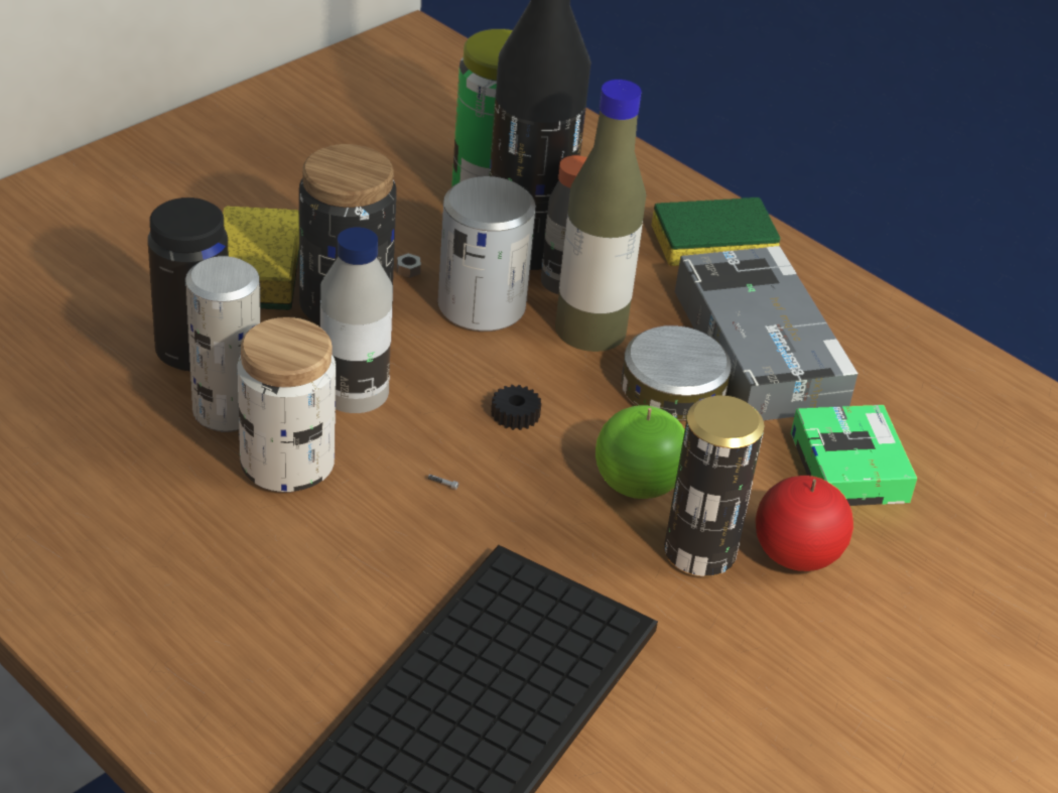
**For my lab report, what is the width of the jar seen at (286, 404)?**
0.07 meters

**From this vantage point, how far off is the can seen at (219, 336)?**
1.35 meters

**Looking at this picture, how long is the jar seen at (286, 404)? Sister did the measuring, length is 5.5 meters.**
That 5.5 meters doesn't fit this picture. I'd estimate 0.13 meters.

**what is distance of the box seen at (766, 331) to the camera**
1.49 meters

